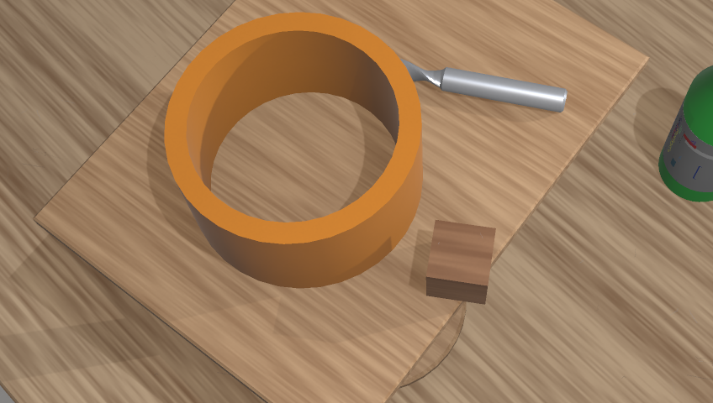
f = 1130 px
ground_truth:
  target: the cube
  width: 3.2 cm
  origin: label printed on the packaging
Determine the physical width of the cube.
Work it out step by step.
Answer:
True size = 3.2 cm, as given
Answer: 3.2 cm
